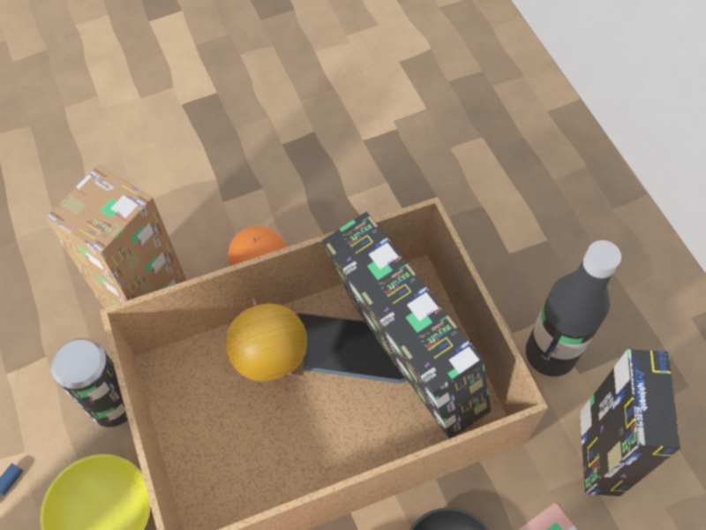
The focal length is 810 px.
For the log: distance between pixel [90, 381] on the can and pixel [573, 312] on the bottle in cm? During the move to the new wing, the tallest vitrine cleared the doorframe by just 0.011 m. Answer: around 47.4 cm
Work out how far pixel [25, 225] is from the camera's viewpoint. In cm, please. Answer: around 102.1 cm
